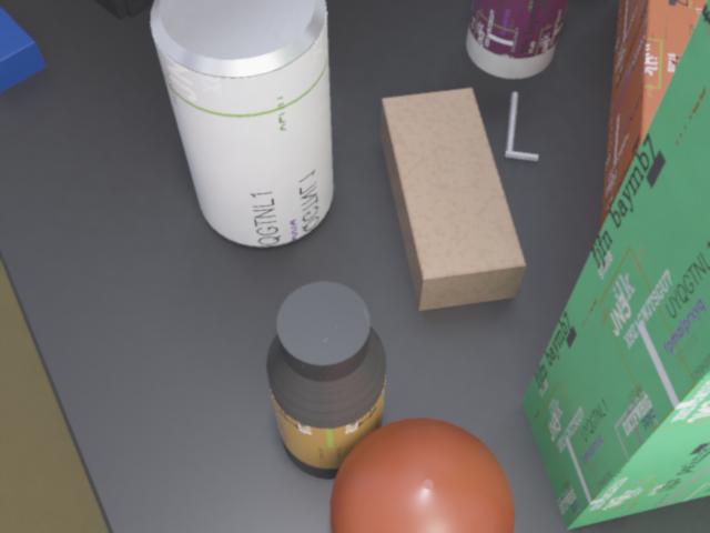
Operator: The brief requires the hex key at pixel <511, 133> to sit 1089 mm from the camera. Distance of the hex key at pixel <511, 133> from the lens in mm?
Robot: 432
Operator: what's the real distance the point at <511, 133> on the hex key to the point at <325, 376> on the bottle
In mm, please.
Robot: 215
